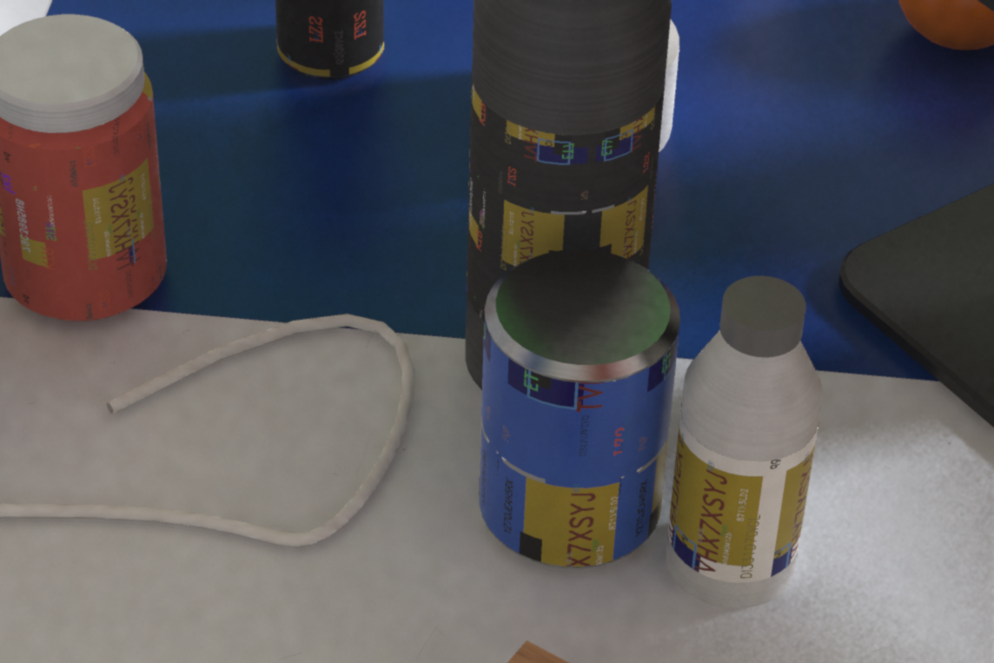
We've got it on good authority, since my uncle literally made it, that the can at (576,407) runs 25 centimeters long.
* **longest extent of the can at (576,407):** 25 centimeters
